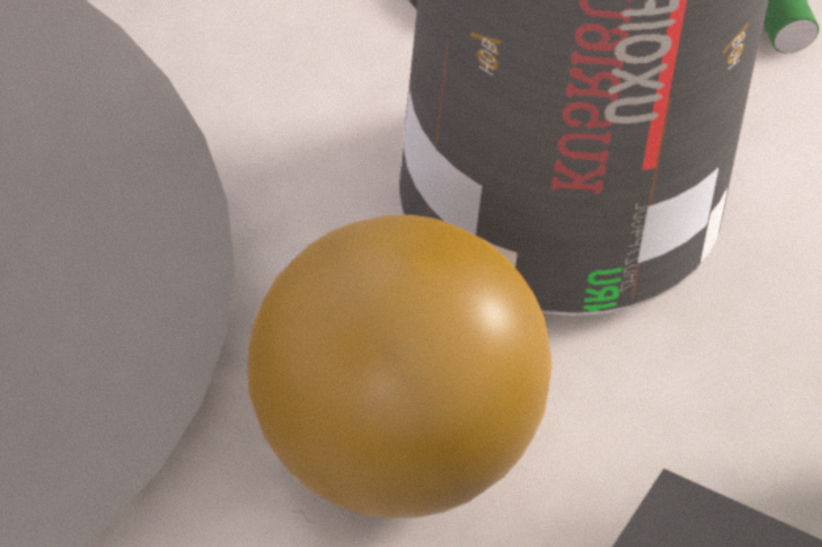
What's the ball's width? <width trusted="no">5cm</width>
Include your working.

Depth ≈ 66.6 cm
Opposite edges: (263, 299), (534, 434)
Size in the image = √((534 − 263)² + (434 − 299)²) = 303 px
Focal length ≈ 3620 px
Physical size = depth × size in the image / focal length = 66.6 × 303 / 3620 = 5.6 cm
